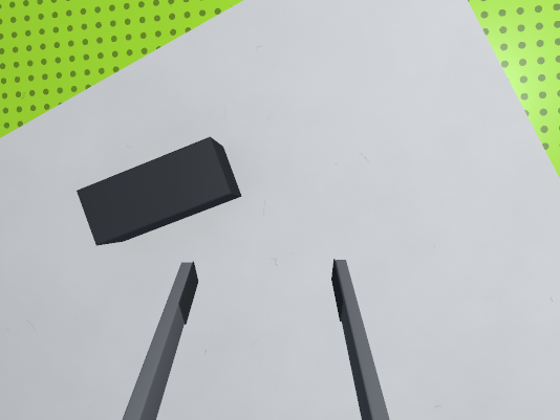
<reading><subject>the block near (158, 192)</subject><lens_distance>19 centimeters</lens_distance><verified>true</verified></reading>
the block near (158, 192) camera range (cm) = 19
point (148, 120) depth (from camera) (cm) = 22.3
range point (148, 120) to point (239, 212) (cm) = 9.3
